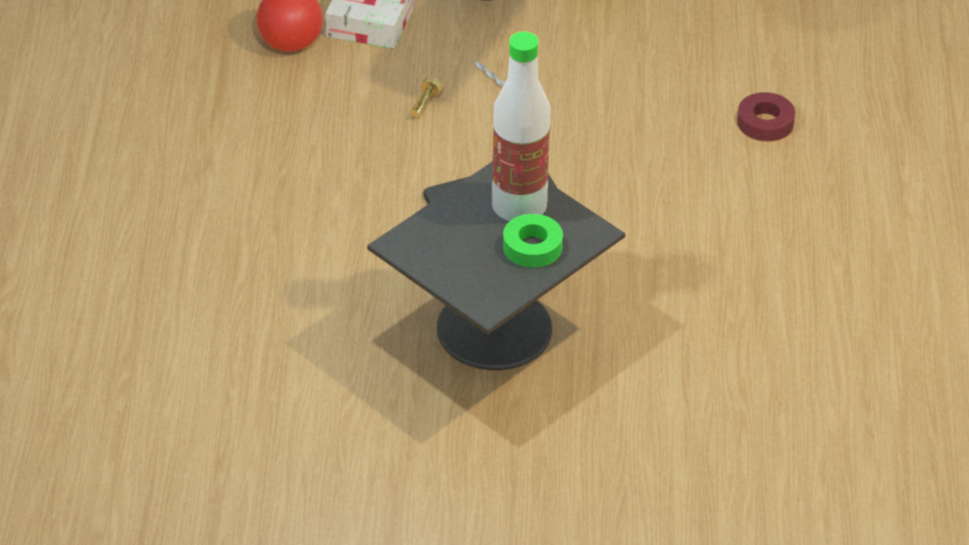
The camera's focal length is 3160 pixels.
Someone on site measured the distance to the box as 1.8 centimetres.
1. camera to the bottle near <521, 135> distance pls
334 centimetres.
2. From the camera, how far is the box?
It looks closer to 385 centimetres, so I'd double-check that 1.8 centimetres.
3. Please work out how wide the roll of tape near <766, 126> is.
7 centimetres.
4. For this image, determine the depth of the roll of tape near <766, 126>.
372 centimetres.
